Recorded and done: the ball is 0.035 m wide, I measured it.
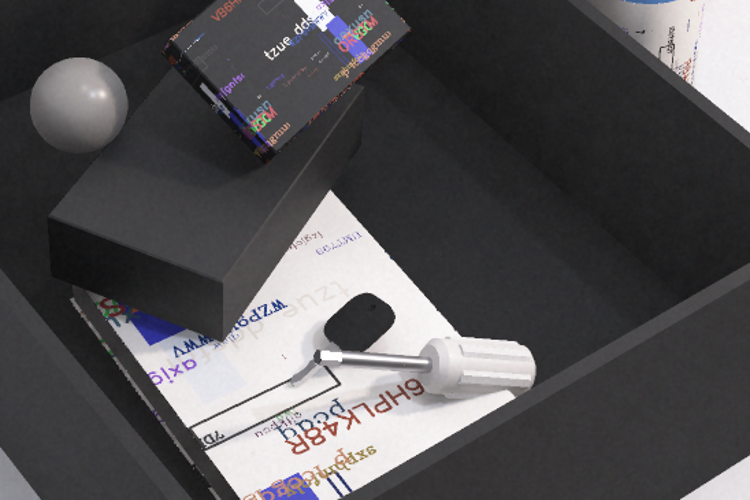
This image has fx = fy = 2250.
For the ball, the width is 0.035 m.
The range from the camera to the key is 0.82 m.
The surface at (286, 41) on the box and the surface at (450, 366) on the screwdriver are 0.138 m apart.
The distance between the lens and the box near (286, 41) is 0.84 m.
